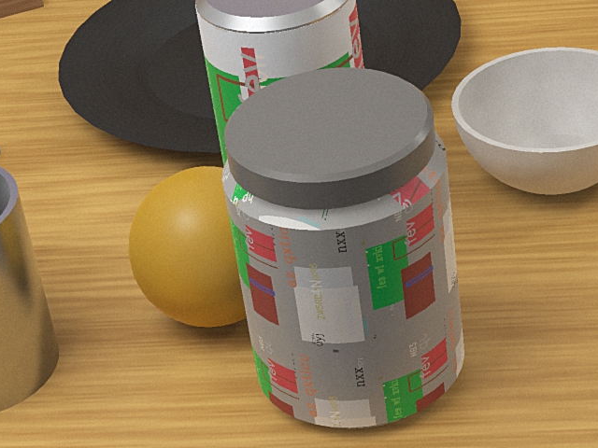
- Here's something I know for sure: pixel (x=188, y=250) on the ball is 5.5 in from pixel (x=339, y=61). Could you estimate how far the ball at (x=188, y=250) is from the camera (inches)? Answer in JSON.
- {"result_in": 39.4}
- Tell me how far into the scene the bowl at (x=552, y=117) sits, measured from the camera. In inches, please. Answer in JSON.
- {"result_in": 46.3}
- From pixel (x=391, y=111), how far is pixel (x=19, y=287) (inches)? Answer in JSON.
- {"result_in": 9.2}
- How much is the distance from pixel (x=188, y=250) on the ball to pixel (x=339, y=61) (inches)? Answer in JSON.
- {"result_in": 5.5}
